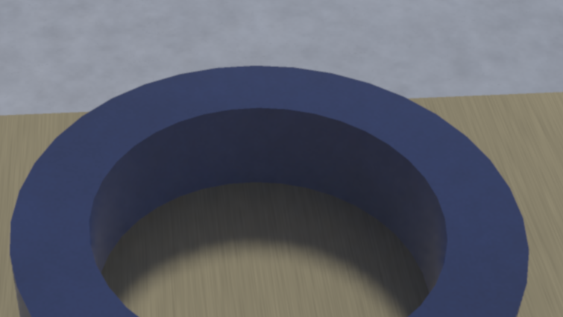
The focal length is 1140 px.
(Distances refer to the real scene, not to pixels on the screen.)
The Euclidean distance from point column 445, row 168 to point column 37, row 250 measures 9.2 cm.
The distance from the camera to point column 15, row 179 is 28.4 cm.
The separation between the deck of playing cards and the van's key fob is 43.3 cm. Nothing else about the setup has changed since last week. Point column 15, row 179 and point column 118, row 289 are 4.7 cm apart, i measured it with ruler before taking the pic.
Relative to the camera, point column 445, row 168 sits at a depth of 26 cm.
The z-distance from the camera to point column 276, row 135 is 27.9 cm.
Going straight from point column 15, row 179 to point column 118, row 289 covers 4.7 cm.
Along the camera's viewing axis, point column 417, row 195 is 26.2 cm out.
